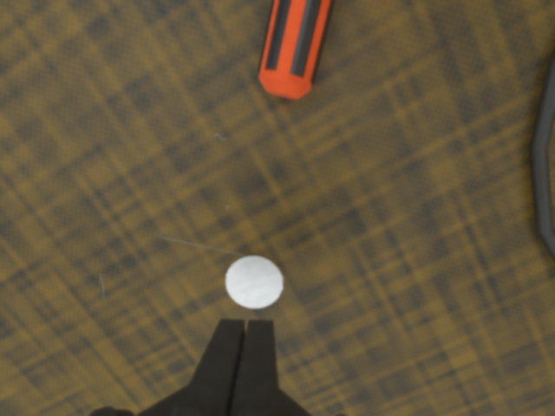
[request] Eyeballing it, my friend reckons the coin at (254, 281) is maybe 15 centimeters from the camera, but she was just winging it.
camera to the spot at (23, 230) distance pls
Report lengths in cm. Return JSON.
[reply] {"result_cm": 11.1}
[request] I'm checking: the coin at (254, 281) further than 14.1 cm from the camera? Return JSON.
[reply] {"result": false}
